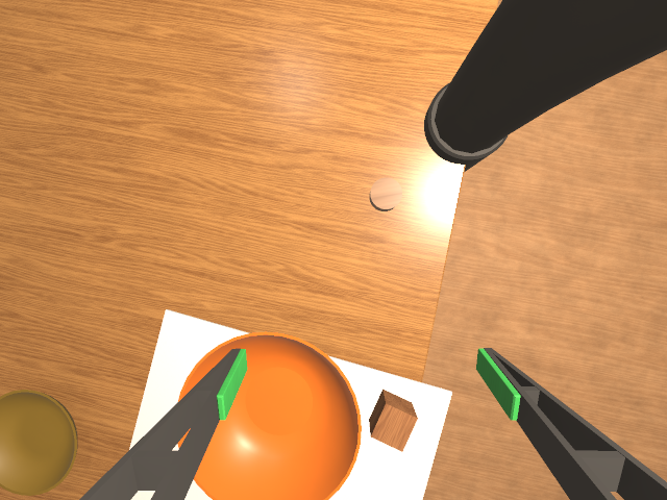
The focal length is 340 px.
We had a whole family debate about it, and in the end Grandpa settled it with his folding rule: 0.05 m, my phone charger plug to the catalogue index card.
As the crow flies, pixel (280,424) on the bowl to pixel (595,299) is 0.98 m.
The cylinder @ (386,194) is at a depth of 0.37 m.
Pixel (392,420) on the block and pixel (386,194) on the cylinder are 0.24 m apart.
